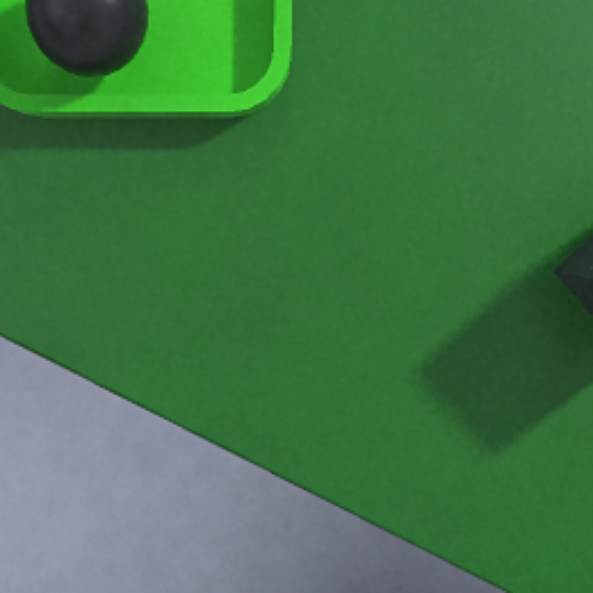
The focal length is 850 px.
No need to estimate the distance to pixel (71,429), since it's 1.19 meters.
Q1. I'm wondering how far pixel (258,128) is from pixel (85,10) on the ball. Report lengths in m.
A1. Roughly 0.073 meters.

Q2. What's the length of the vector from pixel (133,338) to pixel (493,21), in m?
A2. Roughly 0.172 meters.

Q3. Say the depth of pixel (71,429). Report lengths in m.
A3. 1.19 meters.

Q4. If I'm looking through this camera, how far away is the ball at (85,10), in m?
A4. Roughly 0.275 meters.

